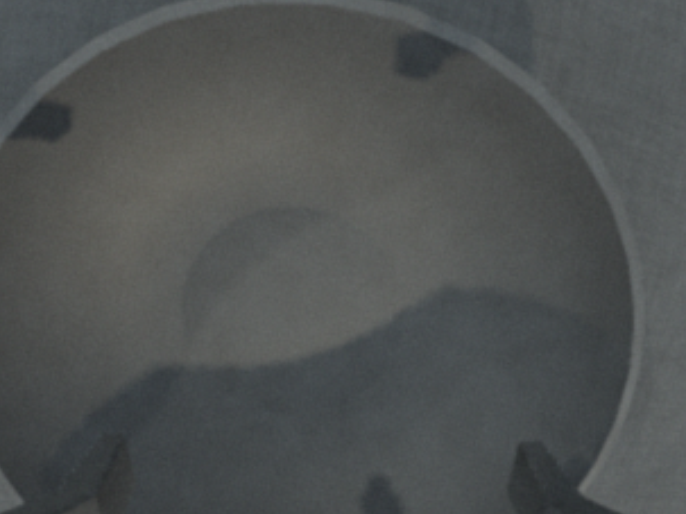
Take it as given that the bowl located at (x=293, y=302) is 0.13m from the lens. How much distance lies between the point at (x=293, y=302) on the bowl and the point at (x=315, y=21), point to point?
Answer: 0.07m
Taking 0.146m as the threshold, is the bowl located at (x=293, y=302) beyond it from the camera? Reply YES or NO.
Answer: NO
